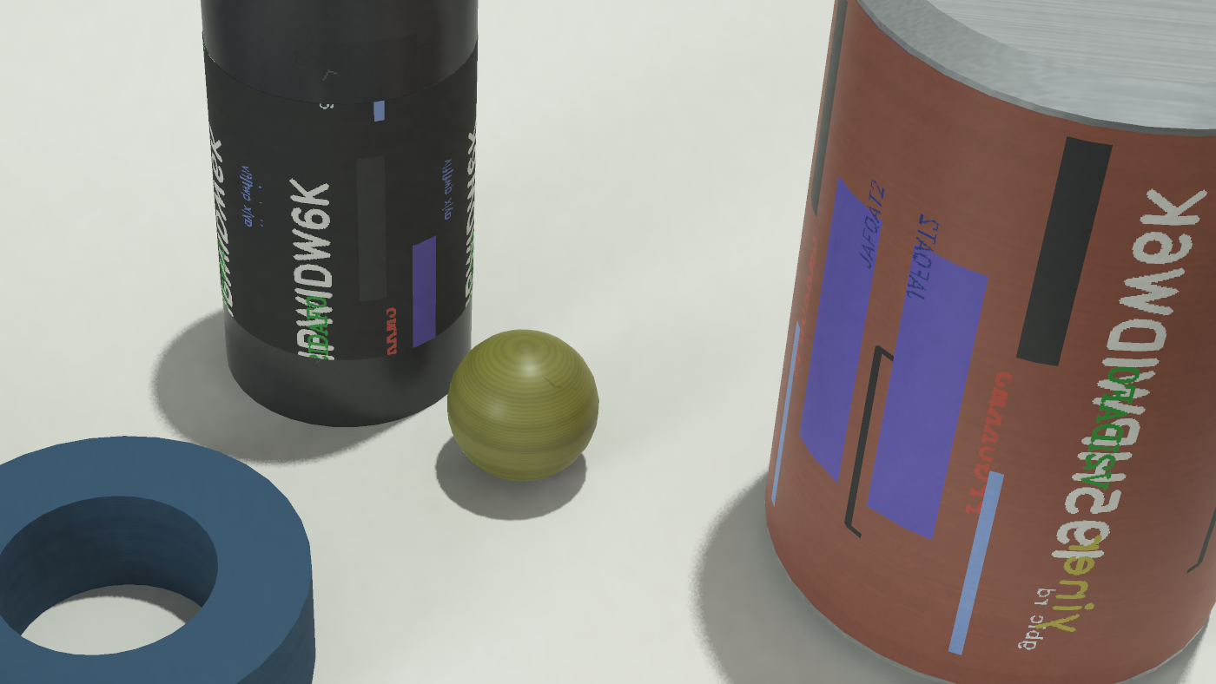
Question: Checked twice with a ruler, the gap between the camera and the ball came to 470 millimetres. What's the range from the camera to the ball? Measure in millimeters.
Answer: 470 millimetres

